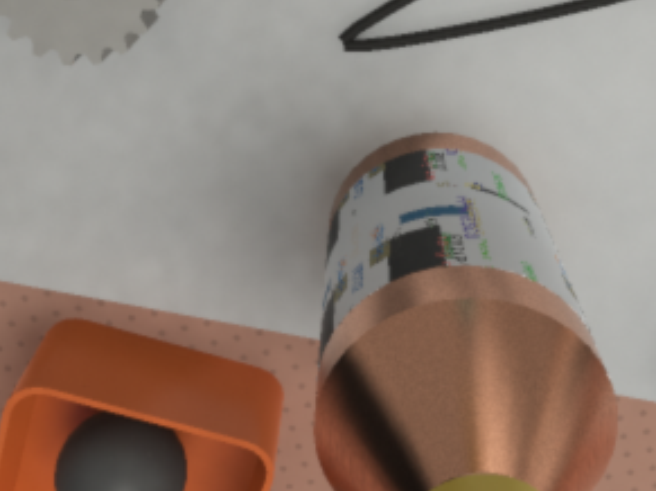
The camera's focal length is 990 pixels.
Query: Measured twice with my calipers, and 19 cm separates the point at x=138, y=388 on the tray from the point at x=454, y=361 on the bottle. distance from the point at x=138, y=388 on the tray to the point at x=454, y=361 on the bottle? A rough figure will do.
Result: 19 cm
